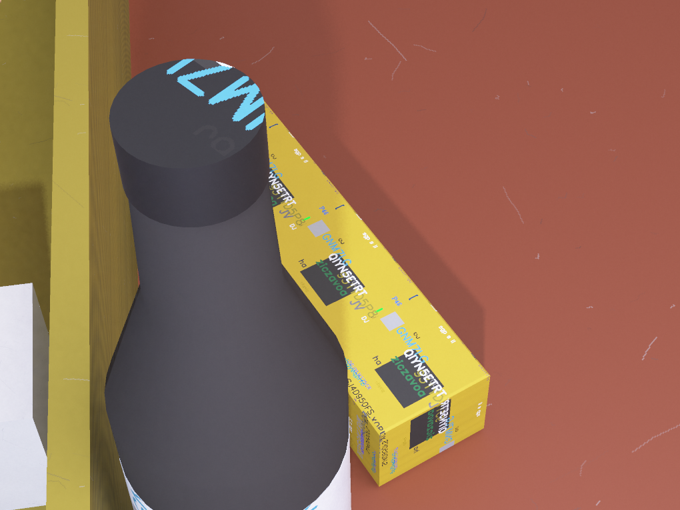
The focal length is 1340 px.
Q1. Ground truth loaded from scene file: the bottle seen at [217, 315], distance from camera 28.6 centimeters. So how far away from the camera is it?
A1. 28.6 centimeters

